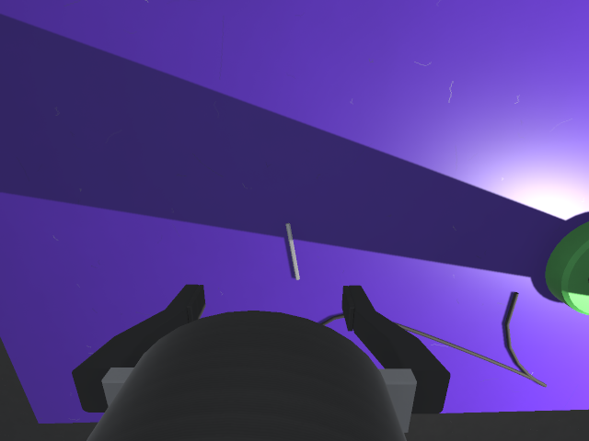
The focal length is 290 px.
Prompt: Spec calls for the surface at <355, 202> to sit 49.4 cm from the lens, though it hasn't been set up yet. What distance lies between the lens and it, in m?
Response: around 0.246 meters

